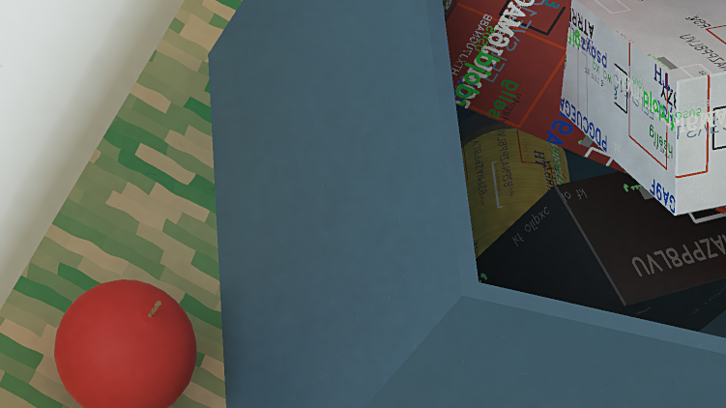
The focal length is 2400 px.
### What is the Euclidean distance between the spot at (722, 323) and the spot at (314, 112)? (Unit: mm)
approx. 321 mm

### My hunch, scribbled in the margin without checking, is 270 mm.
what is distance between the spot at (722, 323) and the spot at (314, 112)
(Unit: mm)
approx. 321 mm

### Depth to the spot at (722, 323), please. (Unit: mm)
approx. 1320 mm

